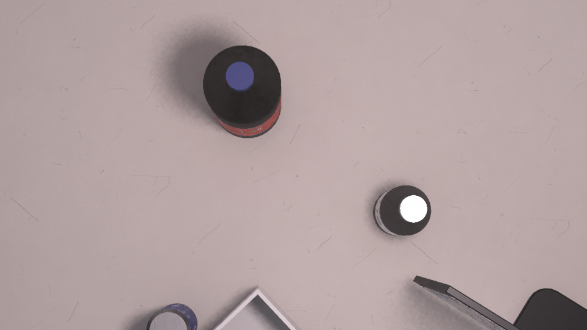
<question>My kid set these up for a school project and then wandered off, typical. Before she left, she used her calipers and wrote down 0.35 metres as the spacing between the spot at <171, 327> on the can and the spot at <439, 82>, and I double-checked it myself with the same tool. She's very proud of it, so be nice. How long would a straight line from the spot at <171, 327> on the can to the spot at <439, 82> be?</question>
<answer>0.35 metres</answer>
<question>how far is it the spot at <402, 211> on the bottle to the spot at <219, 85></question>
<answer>0.18 metres</answer>
